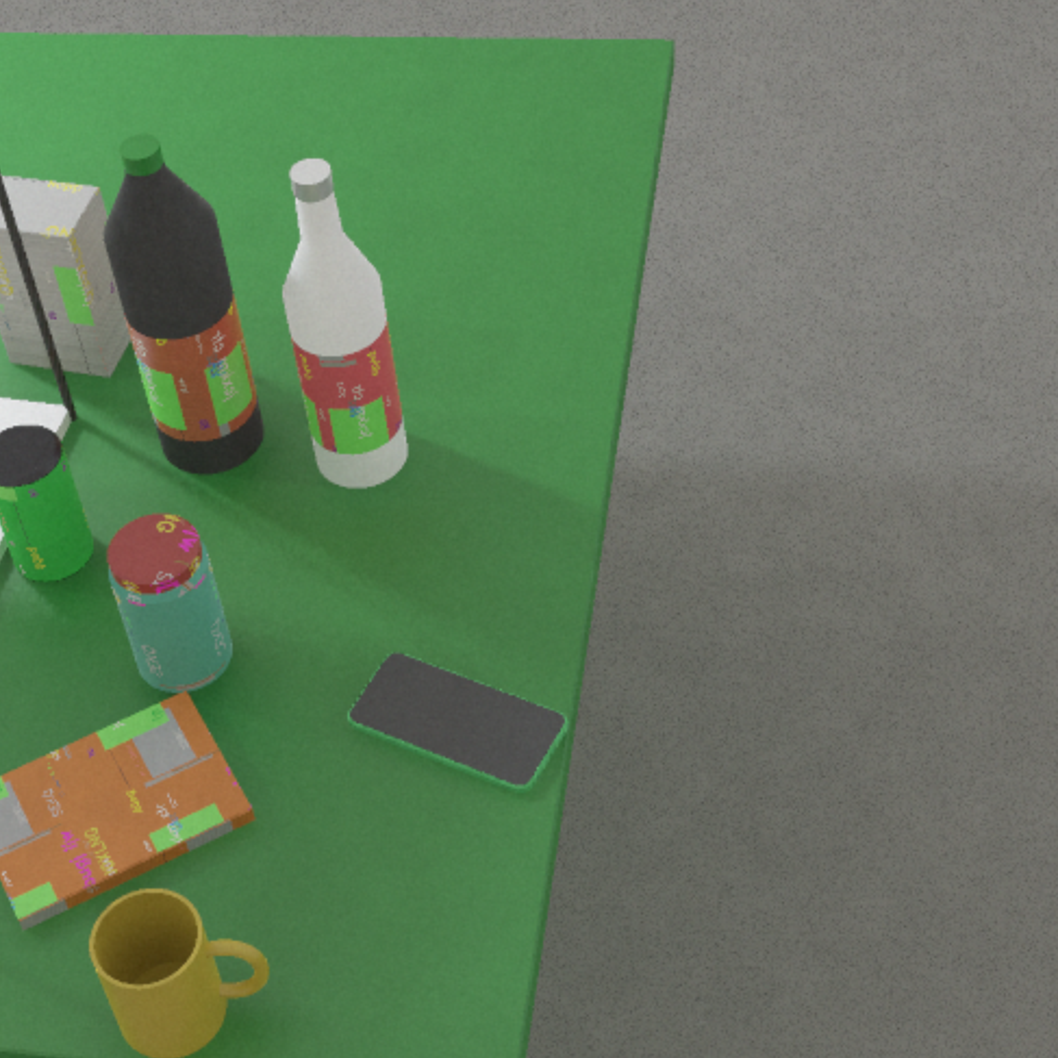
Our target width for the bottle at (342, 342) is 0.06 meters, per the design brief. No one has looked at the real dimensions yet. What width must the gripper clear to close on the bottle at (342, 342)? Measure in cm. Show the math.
Distance from the camera ≈ 168.0 cm
Edges: (290, 332), (386, 313)
Size in pixels = √((386 − 290)² + (332 − 313)²) = 98 px
Focal length ≈ 2200 px
Real size = distance from the camera × size in pixels ÷ focal length = 168.0 × 98 ÷ 2200 = 7.5 cm
